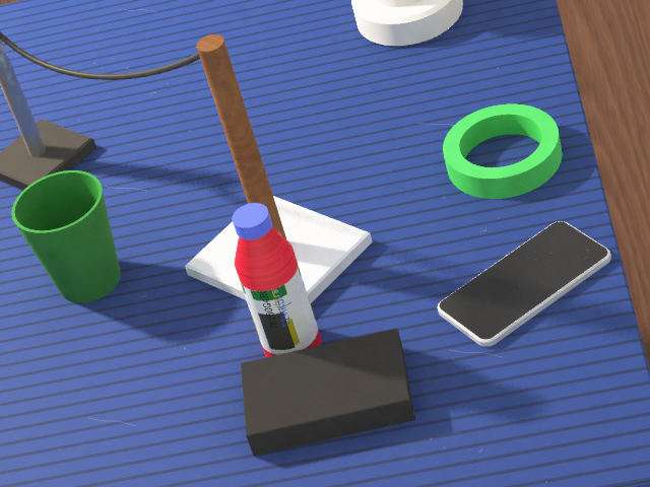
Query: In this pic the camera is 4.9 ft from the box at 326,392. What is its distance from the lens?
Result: 4.9 ft, going by the figure you gave.
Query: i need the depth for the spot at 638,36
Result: 9.5 ft from the camera.
